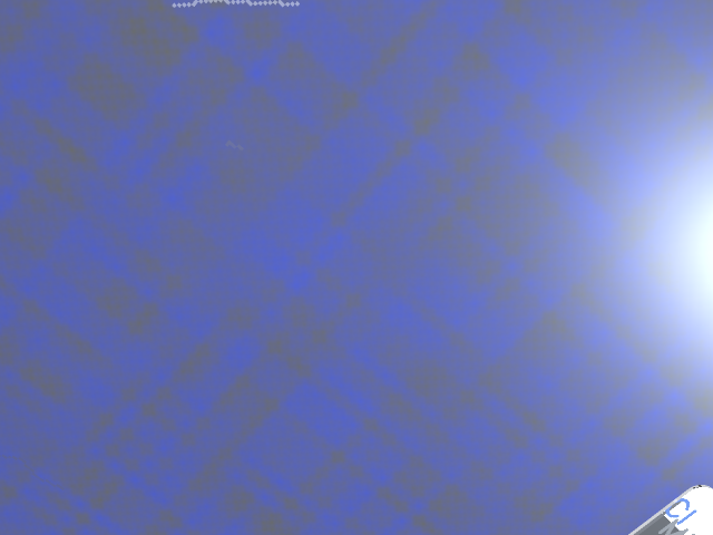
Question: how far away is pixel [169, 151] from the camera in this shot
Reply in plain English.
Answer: Roughly 120 millimeters from the viewpoint.

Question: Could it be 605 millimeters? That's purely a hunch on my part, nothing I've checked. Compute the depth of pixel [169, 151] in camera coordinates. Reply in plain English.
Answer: Looks like 120 millimeters.

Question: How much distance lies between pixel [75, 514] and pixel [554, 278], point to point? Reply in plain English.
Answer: ~100 millimeters

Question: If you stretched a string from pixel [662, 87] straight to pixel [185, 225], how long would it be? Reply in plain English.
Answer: About 81 millimeters apart.

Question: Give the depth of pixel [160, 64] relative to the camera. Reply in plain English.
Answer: Close to 116 millimeters.

